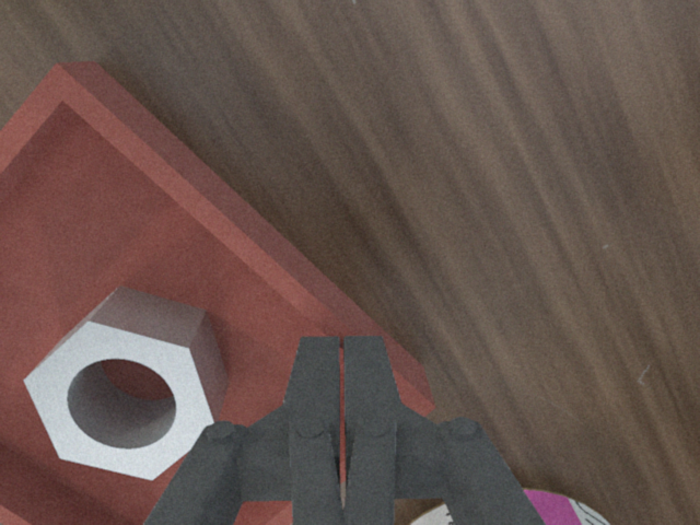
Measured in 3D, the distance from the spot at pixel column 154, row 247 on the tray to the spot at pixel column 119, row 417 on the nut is 4.5cm.
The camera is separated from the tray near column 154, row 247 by 14cm.
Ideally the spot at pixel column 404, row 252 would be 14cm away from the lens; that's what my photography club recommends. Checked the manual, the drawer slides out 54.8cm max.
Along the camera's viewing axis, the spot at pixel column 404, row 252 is 14.6cm out.
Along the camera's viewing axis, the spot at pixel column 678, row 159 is 14cm out.
